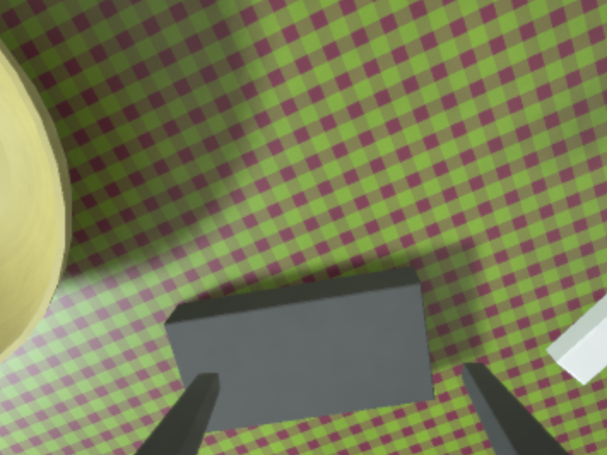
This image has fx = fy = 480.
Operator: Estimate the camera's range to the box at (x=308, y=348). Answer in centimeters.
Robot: about 24.6 cm
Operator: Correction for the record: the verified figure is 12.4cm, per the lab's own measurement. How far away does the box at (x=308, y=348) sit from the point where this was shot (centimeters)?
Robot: 12.4 cm
